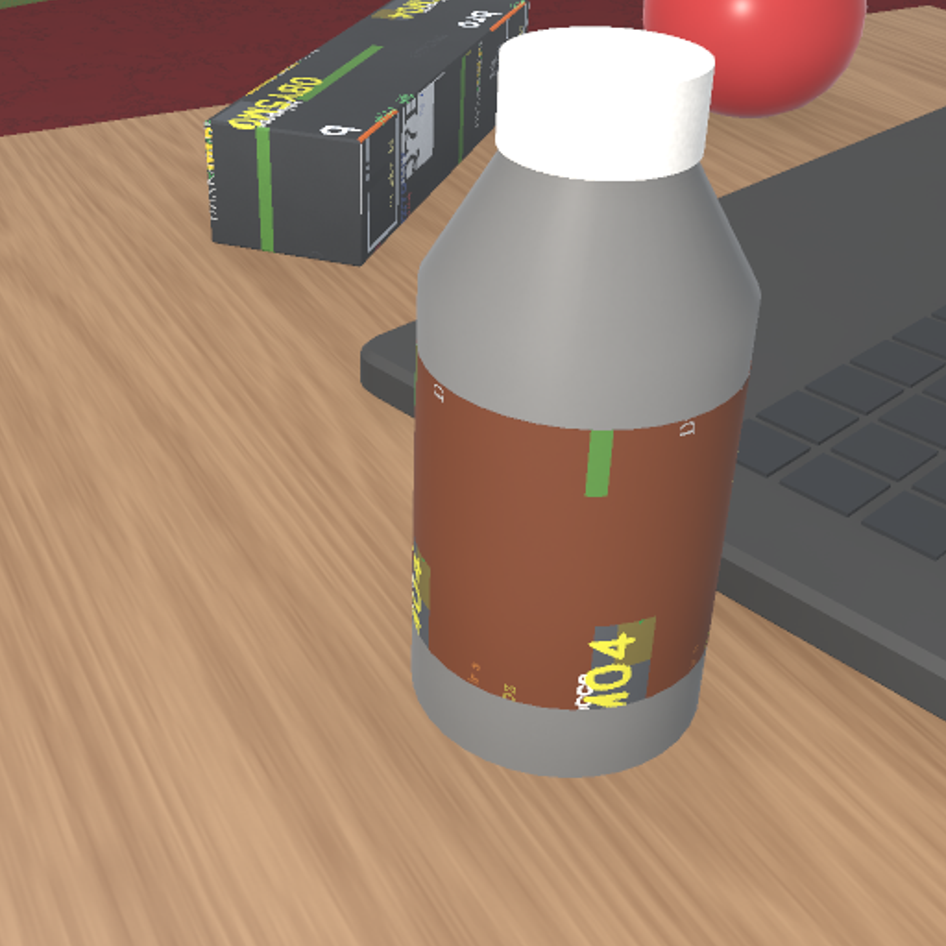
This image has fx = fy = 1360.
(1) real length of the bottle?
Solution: 4.7 inches
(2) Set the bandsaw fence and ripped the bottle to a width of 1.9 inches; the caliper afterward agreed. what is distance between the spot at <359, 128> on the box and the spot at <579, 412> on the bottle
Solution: 8.4 inches
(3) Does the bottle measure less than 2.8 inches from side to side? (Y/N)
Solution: Y
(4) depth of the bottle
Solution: 7.4 inches
